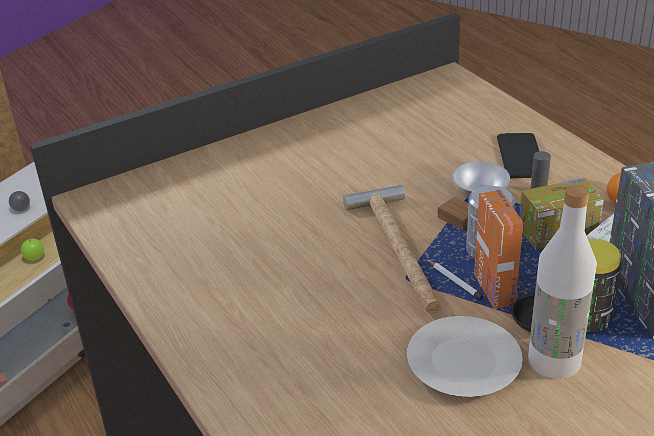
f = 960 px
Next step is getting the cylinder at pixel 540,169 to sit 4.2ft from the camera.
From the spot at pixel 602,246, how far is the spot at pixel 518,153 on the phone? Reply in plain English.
Estimated: 1.5ft.
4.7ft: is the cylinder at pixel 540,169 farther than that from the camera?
yep
